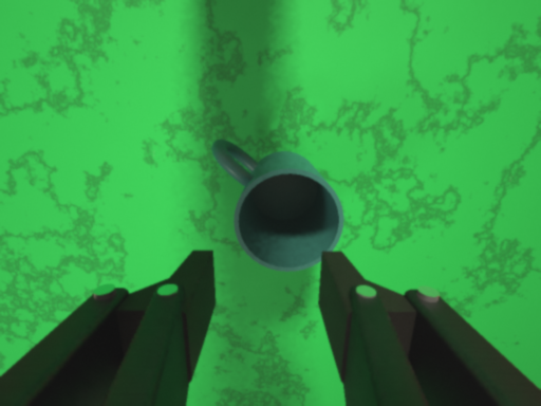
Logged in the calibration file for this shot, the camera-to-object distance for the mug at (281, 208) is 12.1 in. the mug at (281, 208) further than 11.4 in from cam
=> yes
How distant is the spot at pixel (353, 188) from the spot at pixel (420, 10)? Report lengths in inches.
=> approximately 7.1 in
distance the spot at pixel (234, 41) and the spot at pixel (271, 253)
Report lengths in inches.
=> approximately 8.1 in
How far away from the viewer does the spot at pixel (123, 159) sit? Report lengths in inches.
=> approximately 11.7 in
